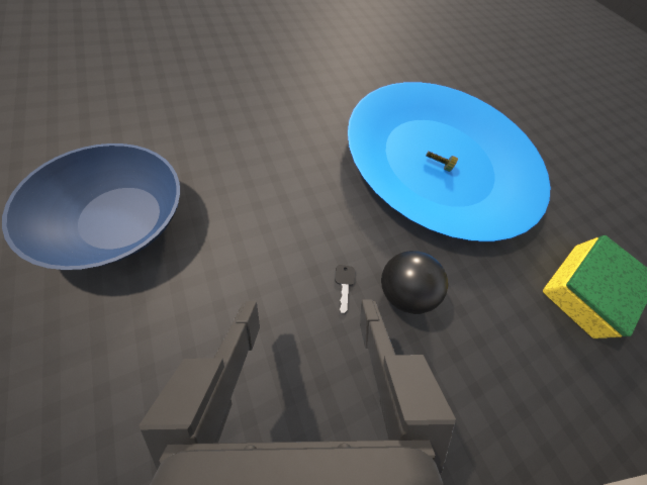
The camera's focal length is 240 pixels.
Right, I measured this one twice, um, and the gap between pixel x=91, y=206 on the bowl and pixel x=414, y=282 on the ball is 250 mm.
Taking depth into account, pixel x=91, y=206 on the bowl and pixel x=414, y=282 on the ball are 250 mm apart.
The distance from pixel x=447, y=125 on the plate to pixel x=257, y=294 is 291 mm.
